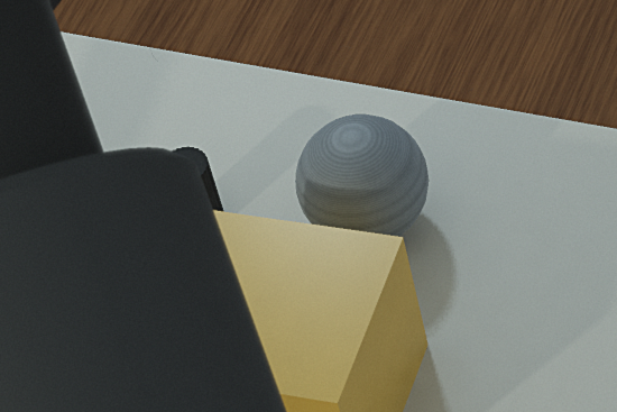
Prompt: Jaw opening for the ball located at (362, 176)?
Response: The width of the ball located at (362, 176) is 42 mm.

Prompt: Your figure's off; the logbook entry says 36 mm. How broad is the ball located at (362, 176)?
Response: The ball located at (362, 176) has a width of 36 mm.

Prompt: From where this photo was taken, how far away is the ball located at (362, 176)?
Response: The distance from the camera to the ball located at (362, 176) is 706 mm.

